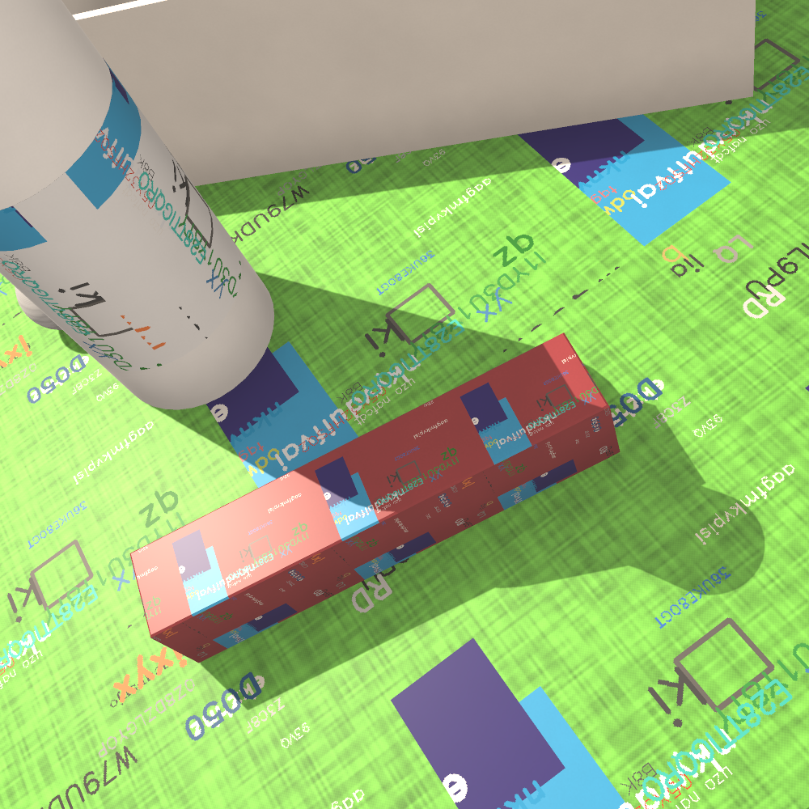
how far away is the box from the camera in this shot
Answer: approx. 38.3 cm
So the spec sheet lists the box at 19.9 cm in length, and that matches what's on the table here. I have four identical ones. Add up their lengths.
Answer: 79.6 cm
